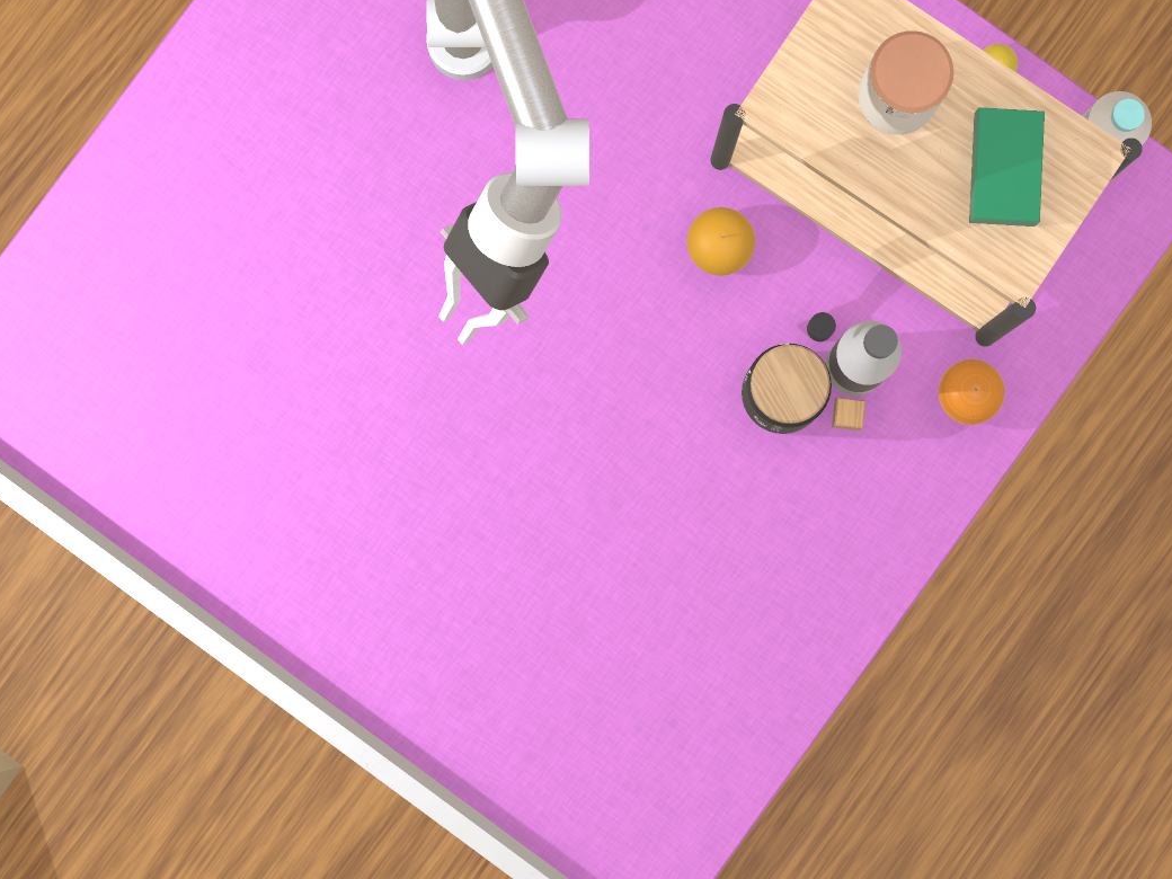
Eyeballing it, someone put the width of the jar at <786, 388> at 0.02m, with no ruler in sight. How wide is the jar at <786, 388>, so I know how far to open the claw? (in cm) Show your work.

Depth ≈ 256.6 cm
Endpoints: (753, 421), (818, 356)
Span in pixels = sqrt((818 - 753)^2 + (421 - 356)^2) = 92 px
Focal length ≈ 2640 px
True span = depth * span in pixels / focal length = 256.6 * 92 / 2640 = 8.9 cm
